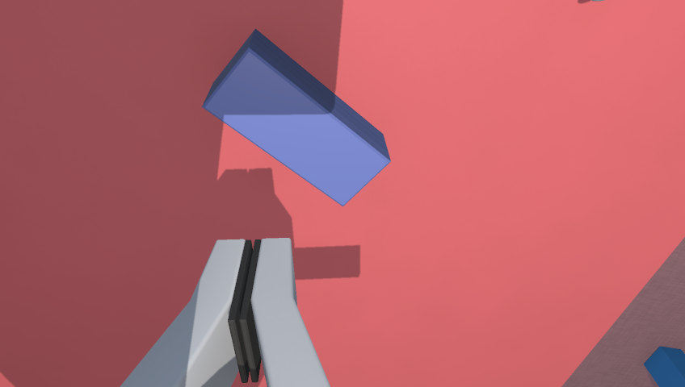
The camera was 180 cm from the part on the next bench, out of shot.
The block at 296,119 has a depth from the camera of 18.4 cm.
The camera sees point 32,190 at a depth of 22.6 cm.
